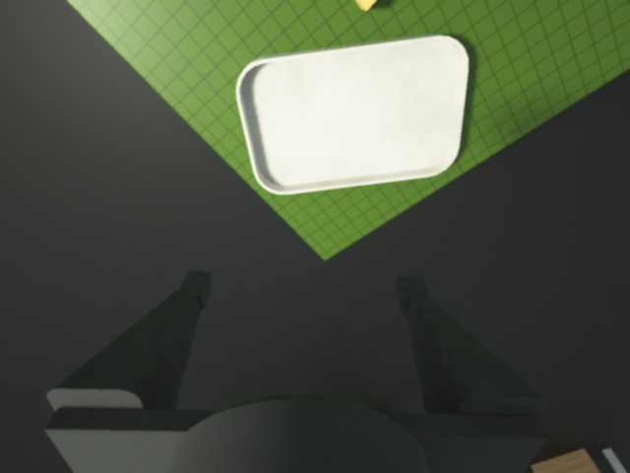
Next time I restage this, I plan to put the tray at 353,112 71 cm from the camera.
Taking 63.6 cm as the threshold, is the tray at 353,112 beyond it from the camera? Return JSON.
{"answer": false}
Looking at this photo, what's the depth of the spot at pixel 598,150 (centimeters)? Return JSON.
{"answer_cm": 111.7}
